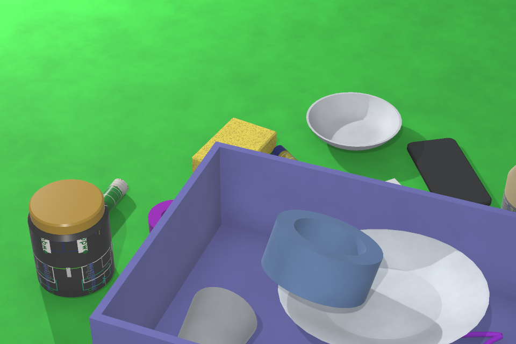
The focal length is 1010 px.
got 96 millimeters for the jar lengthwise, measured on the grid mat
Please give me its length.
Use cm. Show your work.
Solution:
Real span: about 9.6 cm (from the question)
There's nothing to calculate: the length is 9.6 cm.
